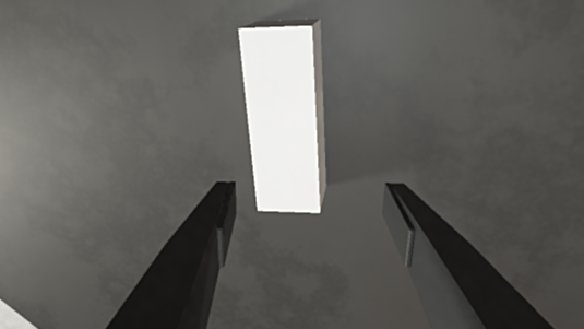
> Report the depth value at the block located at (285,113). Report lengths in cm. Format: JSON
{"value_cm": 27.2}
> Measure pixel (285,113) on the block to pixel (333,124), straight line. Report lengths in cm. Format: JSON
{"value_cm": 5.3}
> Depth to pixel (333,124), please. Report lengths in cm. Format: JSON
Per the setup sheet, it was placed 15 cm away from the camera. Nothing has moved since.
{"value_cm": 15}
